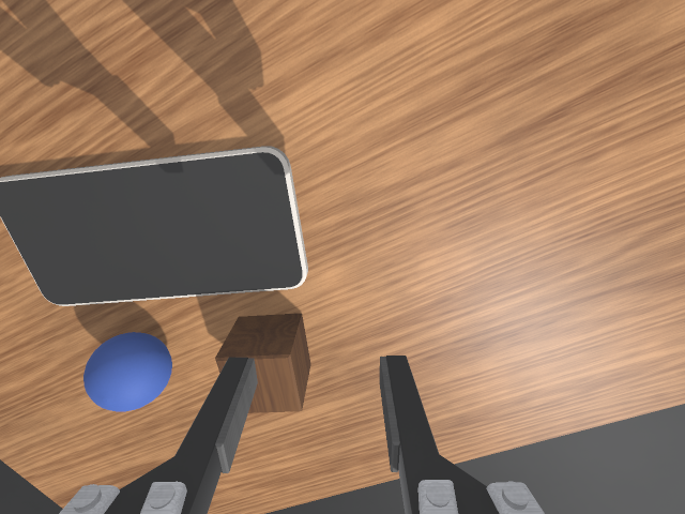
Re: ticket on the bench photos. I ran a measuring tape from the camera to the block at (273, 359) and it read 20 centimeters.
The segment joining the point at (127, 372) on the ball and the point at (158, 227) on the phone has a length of 9.2 centimeters.
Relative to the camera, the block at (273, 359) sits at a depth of 20 centimeters.
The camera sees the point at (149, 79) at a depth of 18.4 centimeters.
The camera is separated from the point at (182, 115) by 19 centimeters.
